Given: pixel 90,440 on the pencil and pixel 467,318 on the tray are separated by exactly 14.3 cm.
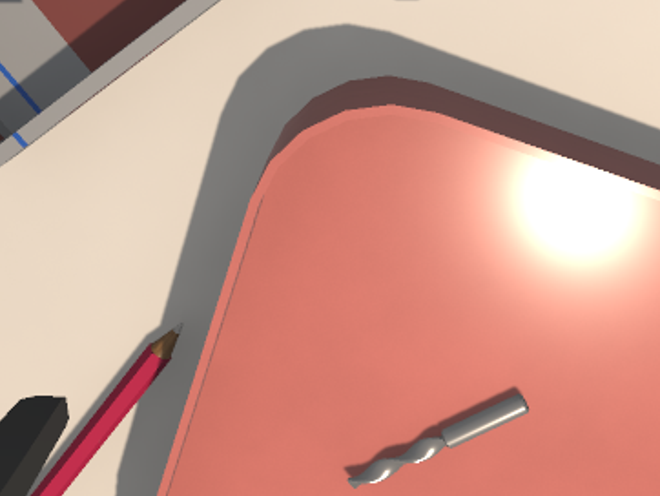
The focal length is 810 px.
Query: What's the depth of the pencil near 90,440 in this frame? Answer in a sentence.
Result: Along the camera's viewing axis, the pencil near 90,440 is 29.9 cm out.
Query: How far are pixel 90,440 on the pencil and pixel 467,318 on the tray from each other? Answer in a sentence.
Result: A straight line from pixel 90,440 on the pencil to pixel 467,318 on the tray would be 14.3 cm long.
